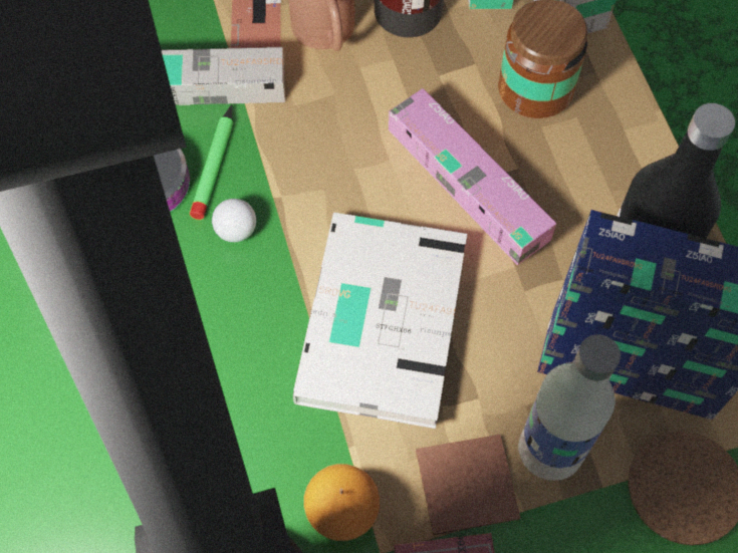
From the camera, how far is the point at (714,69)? 2177 millimetres.
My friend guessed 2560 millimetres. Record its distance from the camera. 2177 millimetres.
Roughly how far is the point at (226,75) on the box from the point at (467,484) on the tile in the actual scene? 484 millimetres.
